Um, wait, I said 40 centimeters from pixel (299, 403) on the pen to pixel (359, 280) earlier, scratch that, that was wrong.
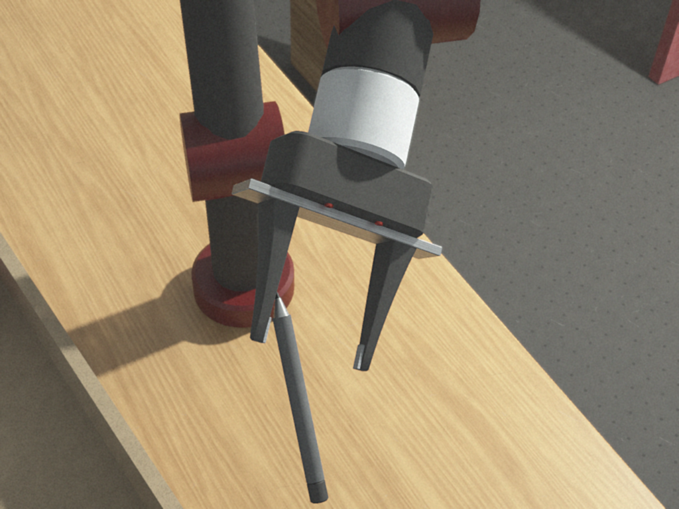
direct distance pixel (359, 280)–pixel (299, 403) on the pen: 51.6 centimeters
